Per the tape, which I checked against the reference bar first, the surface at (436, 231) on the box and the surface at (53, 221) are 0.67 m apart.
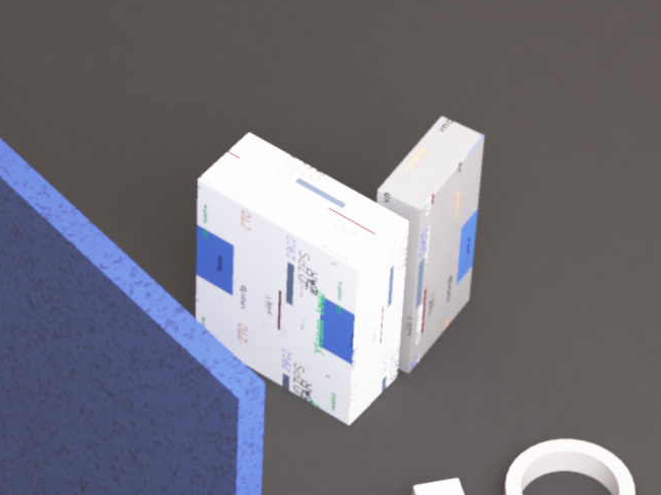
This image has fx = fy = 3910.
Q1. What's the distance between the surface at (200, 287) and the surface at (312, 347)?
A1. About 0.11 m.

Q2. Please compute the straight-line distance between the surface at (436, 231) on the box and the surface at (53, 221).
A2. 0.67 m.

